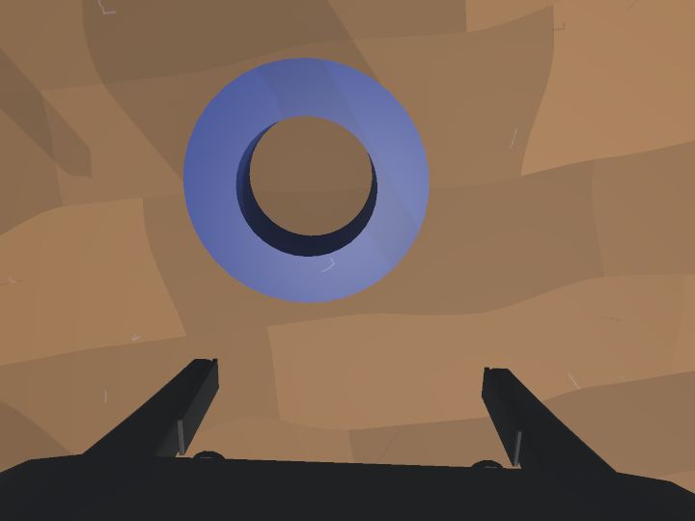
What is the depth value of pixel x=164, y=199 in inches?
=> 5.3 inches.
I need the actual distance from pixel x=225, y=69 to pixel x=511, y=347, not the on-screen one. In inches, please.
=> 4.3 inches.
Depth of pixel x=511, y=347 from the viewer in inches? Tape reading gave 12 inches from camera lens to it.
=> 12 inches.
